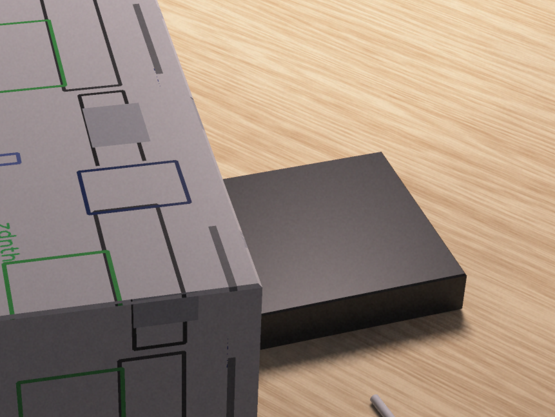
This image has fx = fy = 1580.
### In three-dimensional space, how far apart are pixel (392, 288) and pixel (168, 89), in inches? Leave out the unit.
10.9

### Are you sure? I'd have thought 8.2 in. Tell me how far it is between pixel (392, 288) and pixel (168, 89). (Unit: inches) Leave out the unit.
10.9

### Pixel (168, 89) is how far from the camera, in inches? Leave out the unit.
16.5

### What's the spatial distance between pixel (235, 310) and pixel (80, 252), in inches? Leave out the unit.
1.5

